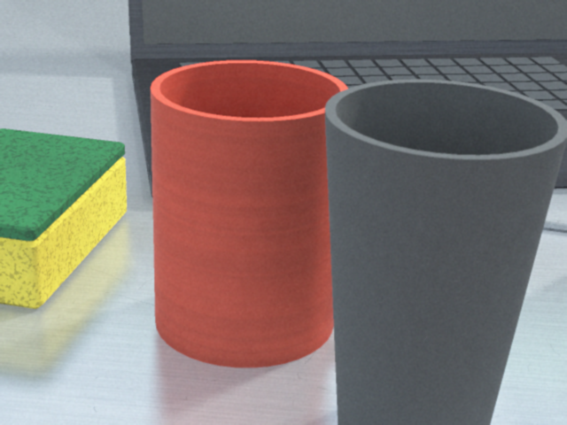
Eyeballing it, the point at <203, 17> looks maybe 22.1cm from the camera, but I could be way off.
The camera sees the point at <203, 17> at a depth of 68.4cm.
